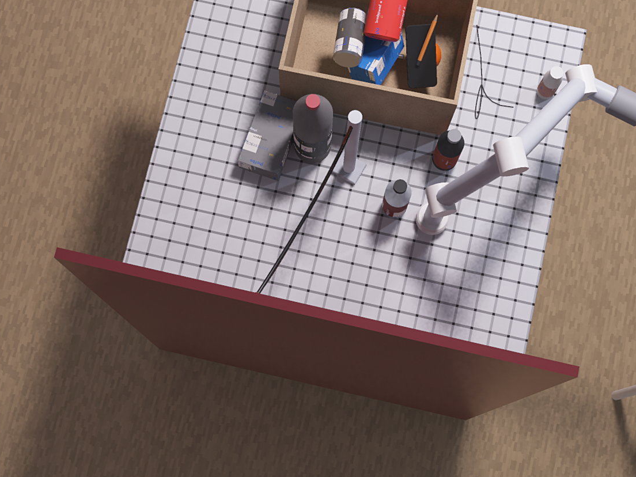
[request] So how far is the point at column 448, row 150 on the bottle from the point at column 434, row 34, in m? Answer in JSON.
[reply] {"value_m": 0.29}
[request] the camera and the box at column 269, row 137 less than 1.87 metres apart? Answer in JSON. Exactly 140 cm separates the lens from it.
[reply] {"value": true}
